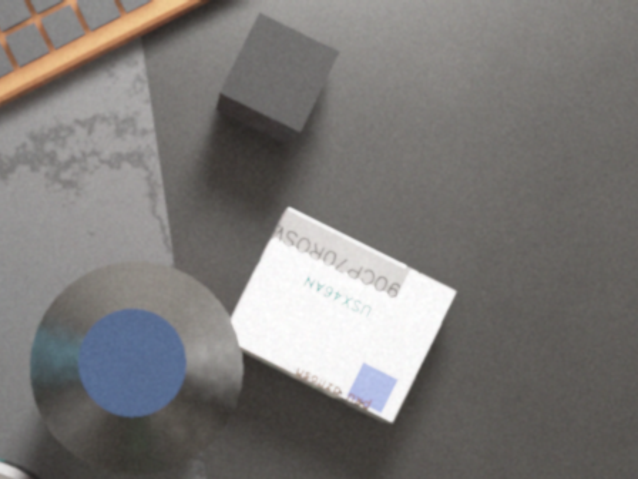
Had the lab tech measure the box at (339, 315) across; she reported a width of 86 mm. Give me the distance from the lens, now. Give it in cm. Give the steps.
Actual size ≈ 8.6 cm (from the question)
Endpoints: (253, 273), (423, 358)
Size in pixels = sqrt((423 - 253)^2 + (358 - 273)^2) = 190 px
Focal length ≈ 1460 px
Depth = focal length * actual size / size in pixels = 1460 * 8.6 / 190 = 66.1 cm
